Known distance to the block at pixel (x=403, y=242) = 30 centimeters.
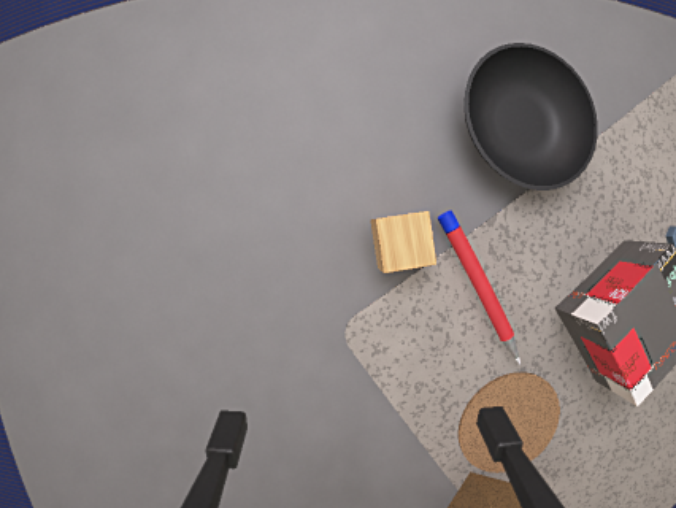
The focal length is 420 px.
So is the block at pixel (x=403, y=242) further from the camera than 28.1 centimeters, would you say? yes
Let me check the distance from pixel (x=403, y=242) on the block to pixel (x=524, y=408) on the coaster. ~20.2 centimeters
